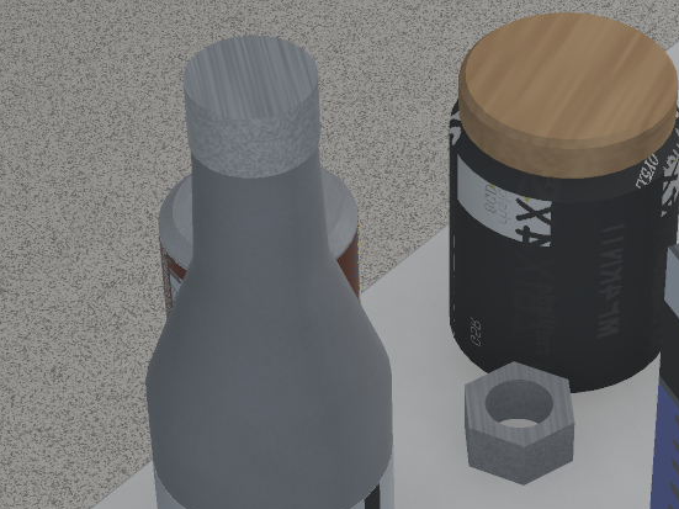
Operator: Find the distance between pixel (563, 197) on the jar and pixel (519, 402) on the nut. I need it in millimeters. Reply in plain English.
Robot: Around 79 mm.
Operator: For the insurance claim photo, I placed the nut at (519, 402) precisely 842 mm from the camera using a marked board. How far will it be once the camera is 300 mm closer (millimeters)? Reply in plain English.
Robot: That comes to 542 mm.
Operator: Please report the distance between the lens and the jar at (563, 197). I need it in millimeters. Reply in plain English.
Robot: 794 mm.
